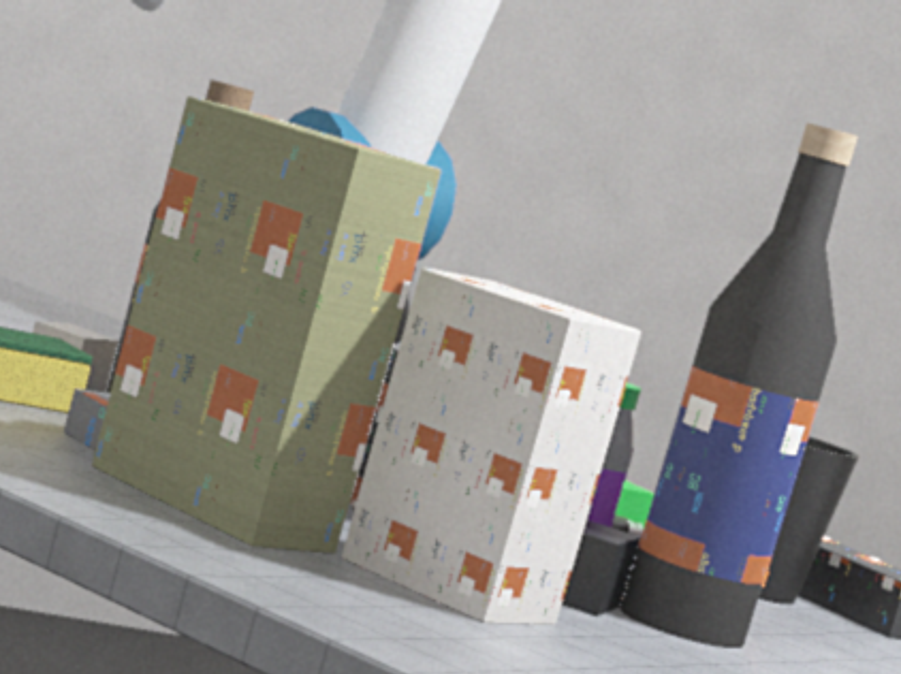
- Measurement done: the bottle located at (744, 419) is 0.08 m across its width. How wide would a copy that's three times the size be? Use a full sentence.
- Going by the figure you gave, it's 0.24 m.
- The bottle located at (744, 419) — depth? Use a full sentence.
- The bottle located at (744, 419) sits 1.49 m from the camera.
